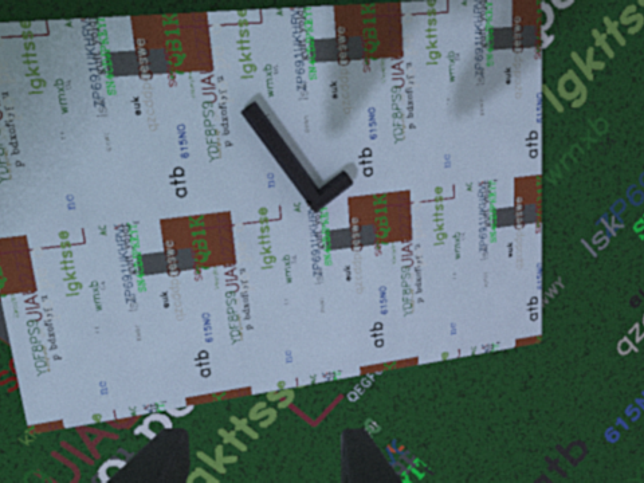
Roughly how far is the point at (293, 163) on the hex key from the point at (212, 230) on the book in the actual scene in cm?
Approx. 3.5 cm.
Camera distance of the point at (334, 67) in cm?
Approx. 20.1 cm.
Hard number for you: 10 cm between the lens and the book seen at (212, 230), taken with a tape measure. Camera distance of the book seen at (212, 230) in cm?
10 cm.
